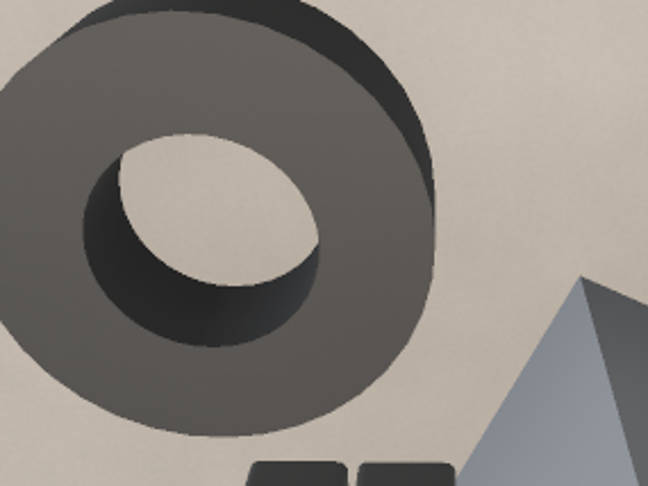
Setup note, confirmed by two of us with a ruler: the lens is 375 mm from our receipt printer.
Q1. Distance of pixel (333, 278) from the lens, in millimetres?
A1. 146 mm

